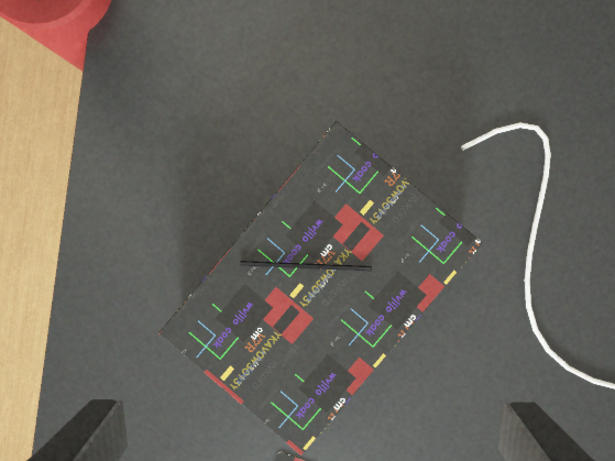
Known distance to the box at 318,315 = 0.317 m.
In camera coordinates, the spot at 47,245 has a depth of 1.59 m.
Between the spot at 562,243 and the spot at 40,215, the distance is 1.758 m.
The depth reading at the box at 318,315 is 0.317 m.
